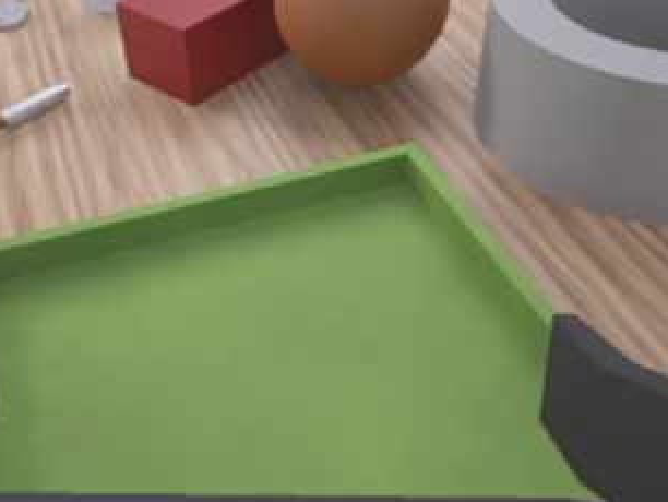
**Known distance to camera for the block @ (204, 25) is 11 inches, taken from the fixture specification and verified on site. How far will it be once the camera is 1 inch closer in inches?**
10 inches.

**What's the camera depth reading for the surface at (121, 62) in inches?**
12.6 inches.

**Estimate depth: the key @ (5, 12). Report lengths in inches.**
13.8 inches.

